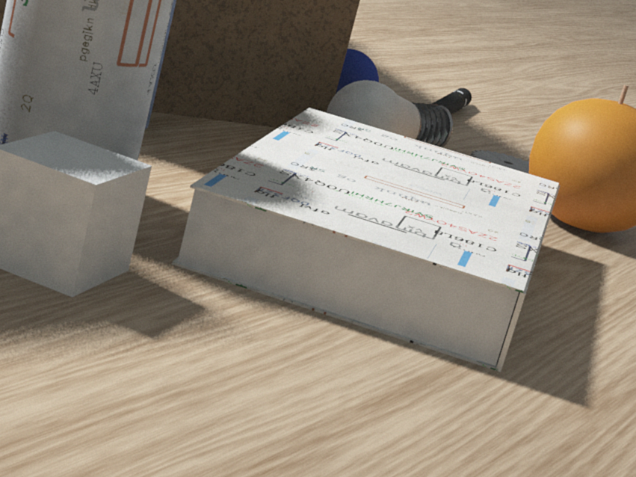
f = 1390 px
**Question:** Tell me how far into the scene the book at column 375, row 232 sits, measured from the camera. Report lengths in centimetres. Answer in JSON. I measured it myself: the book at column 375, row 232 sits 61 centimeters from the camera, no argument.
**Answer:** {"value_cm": 61}

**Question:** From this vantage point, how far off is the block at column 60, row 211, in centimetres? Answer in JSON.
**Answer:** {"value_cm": 54.8}

